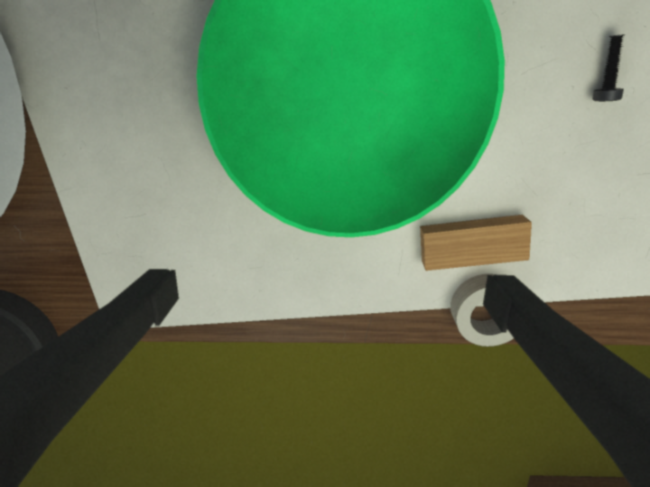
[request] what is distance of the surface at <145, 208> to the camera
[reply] 29.8 centimetres
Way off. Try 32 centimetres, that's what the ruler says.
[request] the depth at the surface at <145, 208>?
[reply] 32 centimetres
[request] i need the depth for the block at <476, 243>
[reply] 30.5 centimetres
